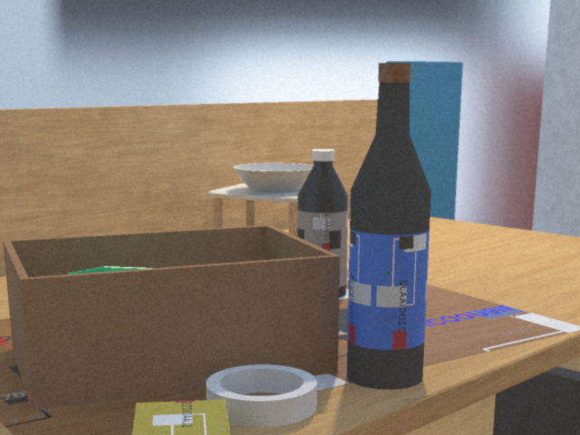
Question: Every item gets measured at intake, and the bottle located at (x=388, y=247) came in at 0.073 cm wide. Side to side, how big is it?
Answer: Roughly 0.073 metres. The 0.073 cm figure must have the wrong number or unit.

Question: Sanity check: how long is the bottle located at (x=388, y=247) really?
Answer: 0.3 metres

